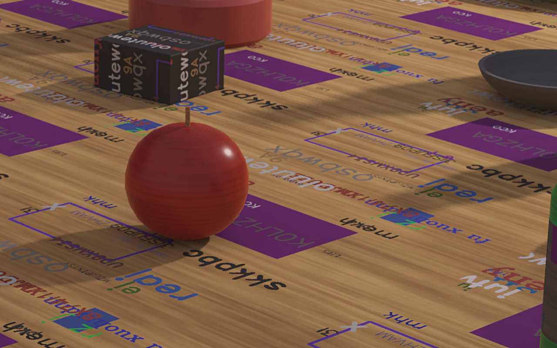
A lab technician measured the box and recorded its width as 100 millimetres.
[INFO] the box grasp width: 100 millimetres
